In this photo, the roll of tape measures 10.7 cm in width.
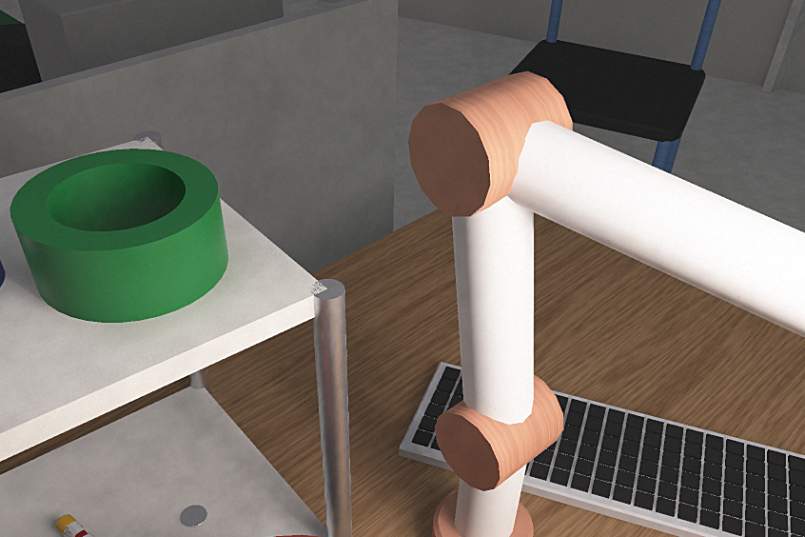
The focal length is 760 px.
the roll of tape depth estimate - 39.9 cm.
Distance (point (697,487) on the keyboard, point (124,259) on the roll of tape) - 53.1 cm.
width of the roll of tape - 10.7 cm.
